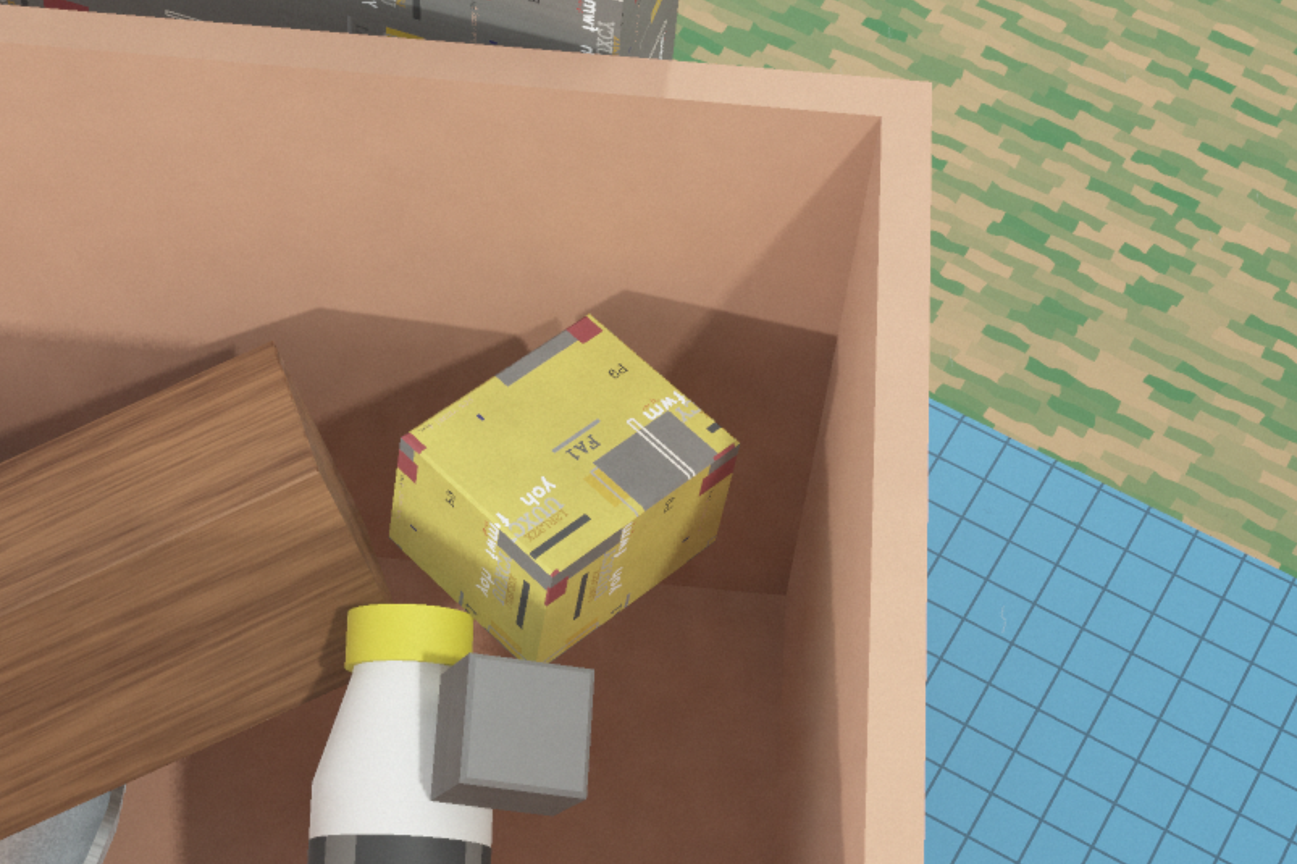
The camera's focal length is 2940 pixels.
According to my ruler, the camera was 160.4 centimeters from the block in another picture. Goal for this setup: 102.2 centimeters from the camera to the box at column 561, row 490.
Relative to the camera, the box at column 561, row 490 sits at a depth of 67.1 centimeters.
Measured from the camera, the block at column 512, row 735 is 64.4 centimeters away.
